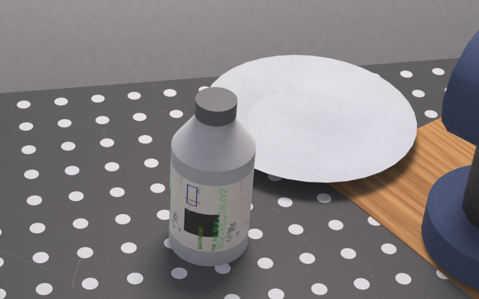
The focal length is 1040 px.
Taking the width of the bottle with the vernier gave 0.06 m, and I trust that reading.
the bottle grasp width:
0.06 m
